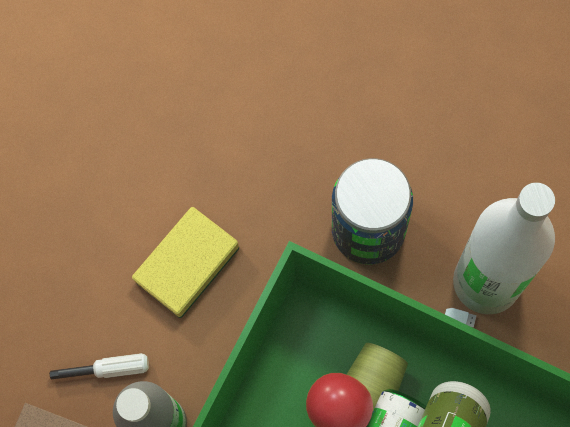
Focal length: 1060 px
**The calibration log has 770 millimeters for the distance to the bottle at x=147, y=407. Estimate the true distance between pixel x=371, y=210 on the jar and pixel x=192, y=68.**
Approximately 259 millimeters

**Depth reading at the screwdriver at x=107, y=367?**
Approximately 901 millimeters

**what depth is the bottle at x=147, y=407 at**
770 millimeters

